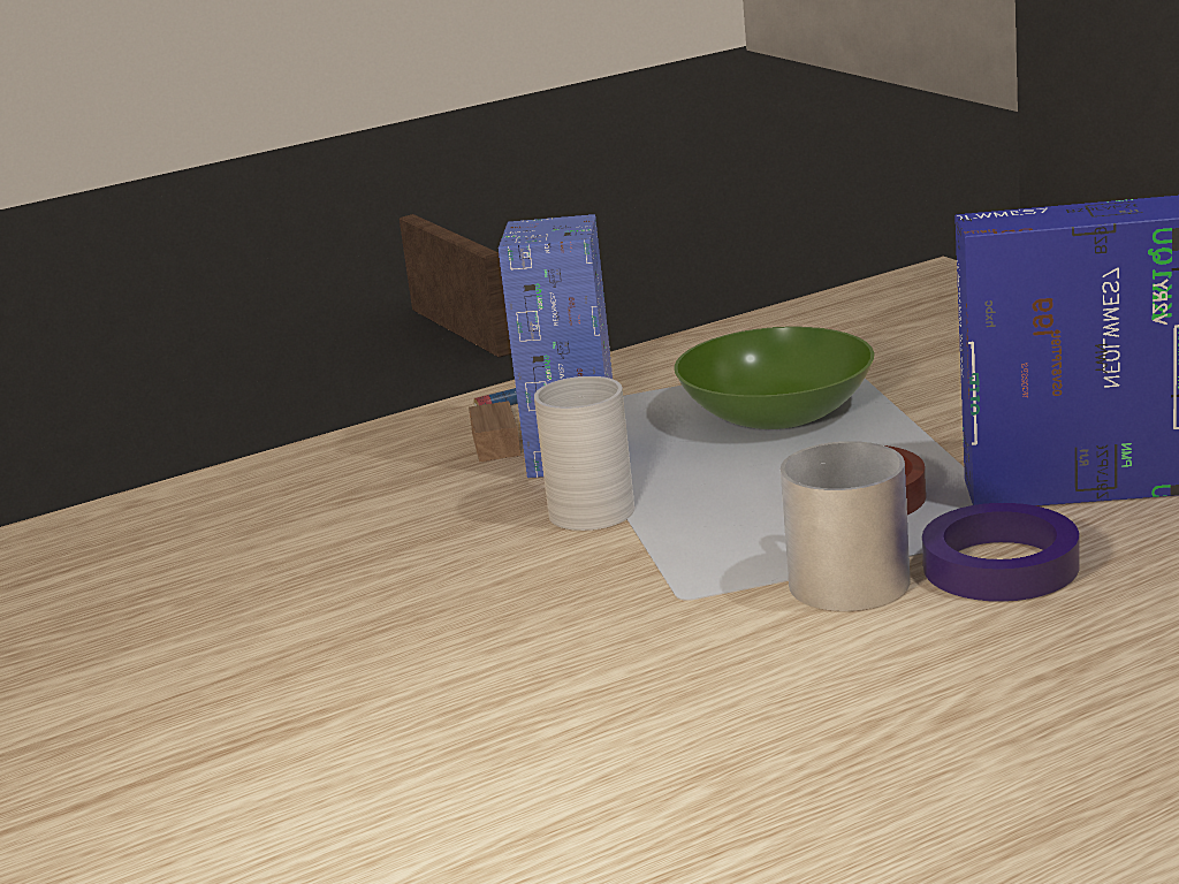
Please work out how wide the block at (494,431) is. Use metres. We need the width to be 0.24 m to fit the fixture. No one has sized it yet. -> 0.04
